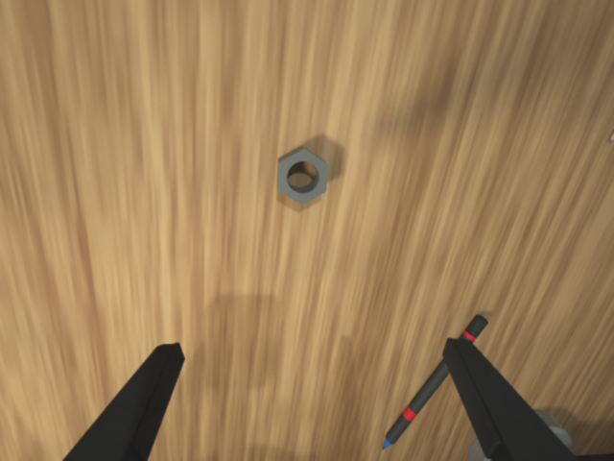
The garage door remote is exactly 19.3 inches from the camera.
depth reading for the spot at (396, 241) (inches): 7.9
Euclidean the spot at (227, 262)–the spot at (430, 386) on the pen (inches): 7.3
